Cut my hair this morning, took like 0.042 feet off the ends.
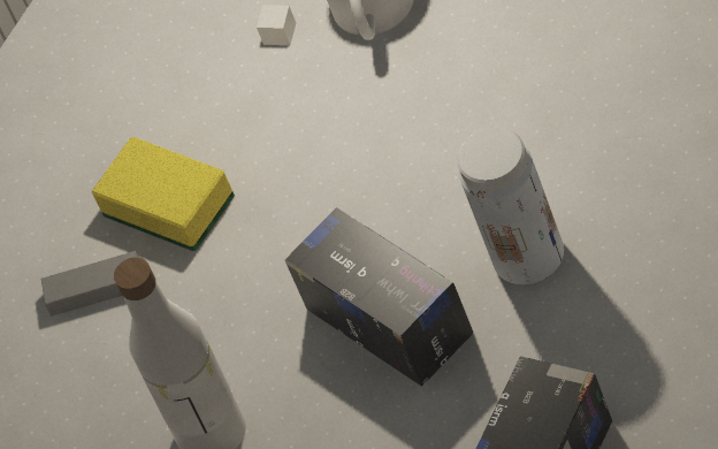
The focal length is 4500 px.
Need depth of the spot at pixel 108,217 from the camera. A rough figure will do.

13 feet

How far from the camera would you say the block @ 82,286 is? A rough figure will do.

13 feet

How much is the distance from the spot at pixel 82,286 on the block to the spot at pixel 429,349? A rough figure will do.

1 foot

